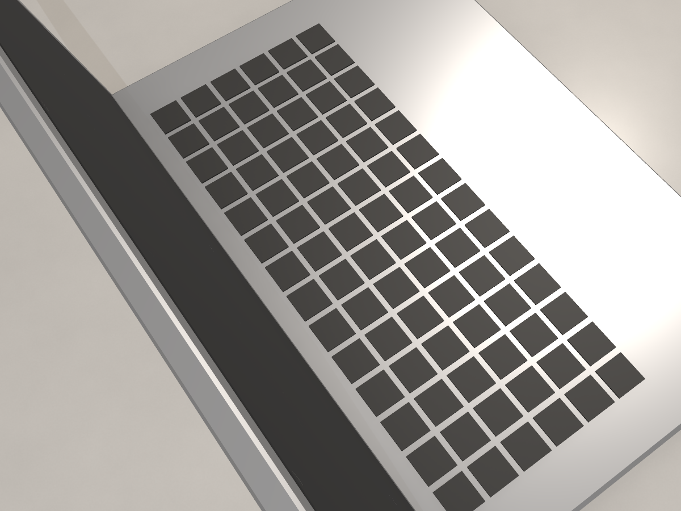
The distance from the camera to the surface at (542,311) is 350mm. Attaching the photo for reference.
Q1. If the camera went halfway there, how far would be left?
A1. 175mm

